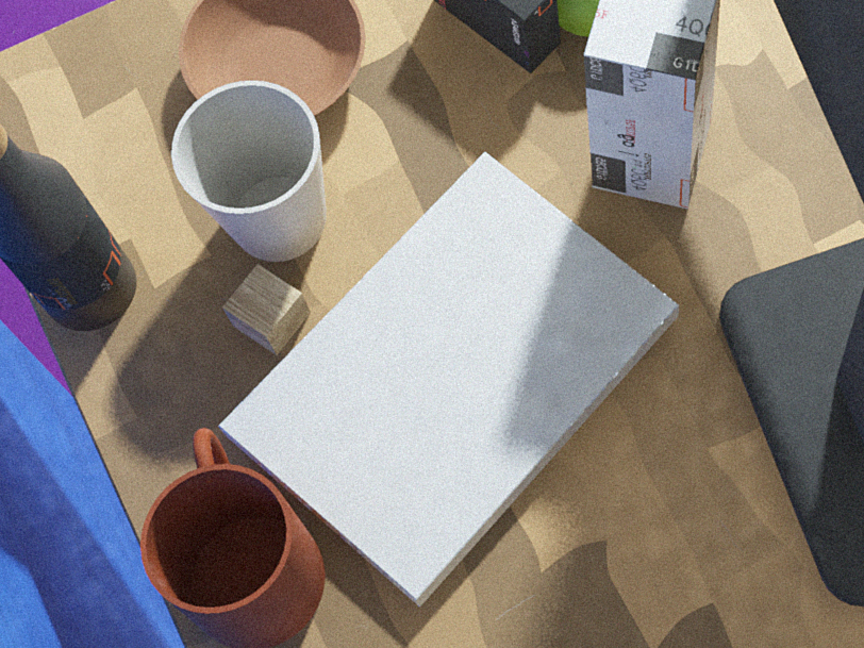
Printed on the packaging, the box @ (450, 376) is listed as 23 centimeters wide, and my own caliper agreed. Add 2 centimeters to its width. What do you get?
Going by the figure you gave, it's 25 centimeters.
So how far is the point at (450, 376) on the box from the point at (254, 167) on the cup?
Measured in 3D, the distance from the point at (450, 376) on the box to the point at (254, 167) on the cup is 26.8 centimeters.
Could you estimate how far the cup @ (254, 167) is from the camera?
The camera sees the cup @ (254, 167) at a depth of 165.6 centimeters.
